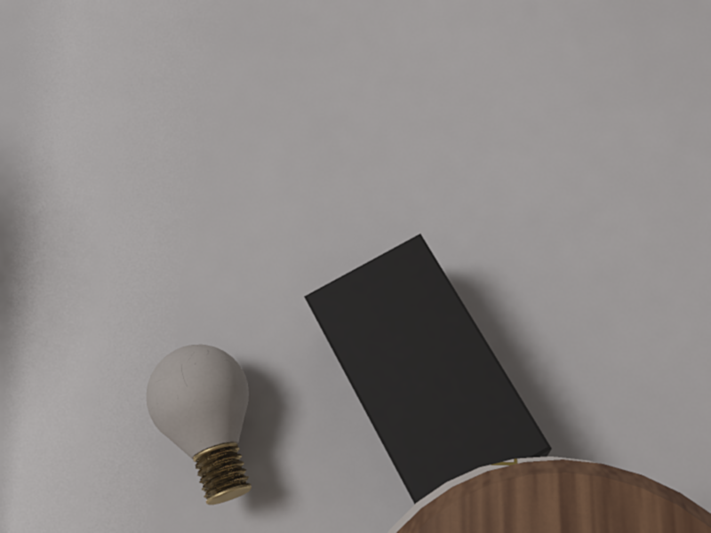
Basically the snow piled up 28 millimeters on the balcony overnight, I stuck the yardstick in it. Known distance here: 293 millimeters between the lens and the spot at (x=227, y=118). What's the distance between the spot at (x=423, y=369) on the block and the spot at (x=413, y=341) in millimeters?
8 millimeters
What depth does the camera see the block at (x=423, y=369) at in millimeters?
224 millimeters
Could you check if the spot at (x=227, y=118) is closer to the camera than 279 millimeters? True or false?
False
